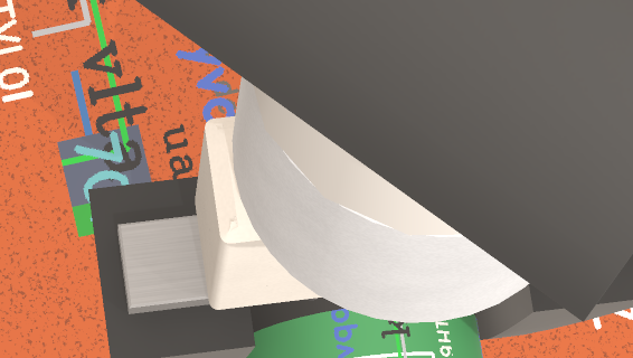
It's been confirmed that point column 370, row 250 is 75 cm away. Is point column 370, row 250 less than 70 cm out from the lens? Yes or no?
no
